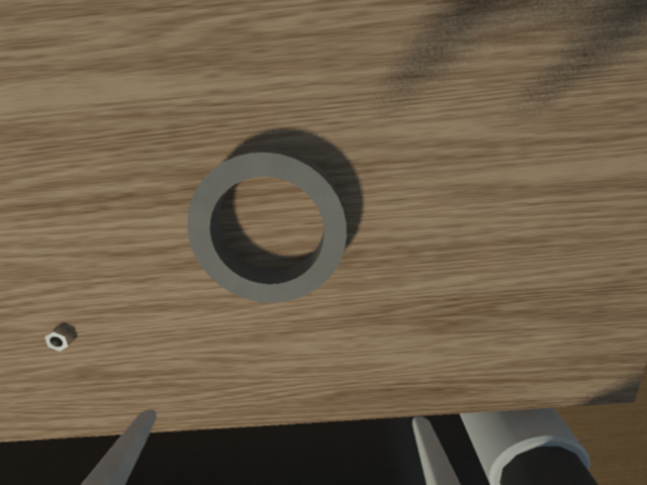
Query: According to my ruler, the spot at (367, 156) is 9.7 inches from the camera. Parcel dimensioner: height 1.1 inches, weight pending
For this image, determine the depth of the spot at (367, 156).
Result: Seen from the camera, the spot at (367, 156) lies at a depth of 9.7 inches.
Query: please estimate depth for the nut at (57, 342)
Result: Relative to the camera, the nut at (57, 342) sits at a depth of 11.7 inches.
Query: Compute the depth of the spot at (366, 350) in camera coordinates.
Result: The camera depth at the spot at (366, 350) is 12 inches.
